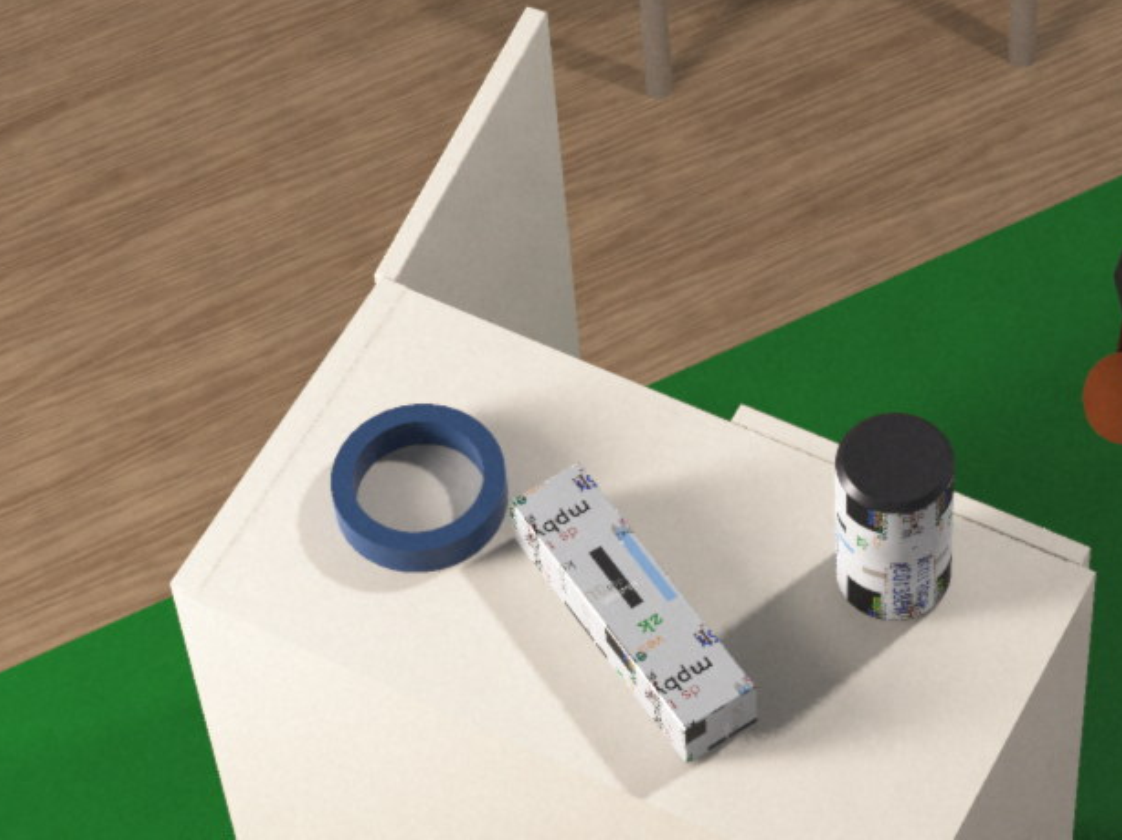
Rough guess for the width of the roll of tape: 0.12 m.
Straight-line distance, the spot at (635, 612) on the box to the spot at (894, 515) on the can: 0.16 m.
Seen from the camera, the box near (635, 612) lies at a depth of 2.28 m.
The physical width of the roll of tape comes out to 0.1 m.
